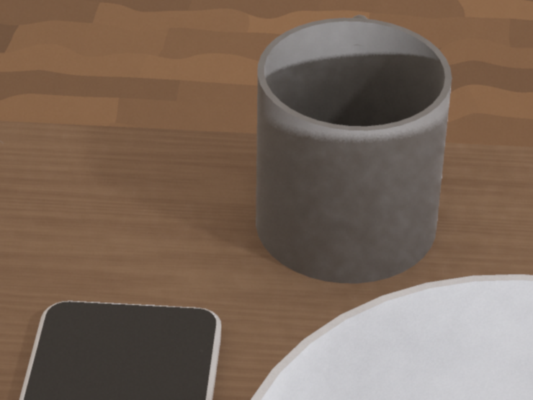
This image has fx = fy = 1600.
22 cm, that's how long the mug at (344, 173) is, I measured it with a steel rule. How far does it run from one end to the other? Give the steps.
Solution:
Physical size = 22.0 cm (as stated)
Answer: 22.0 cm
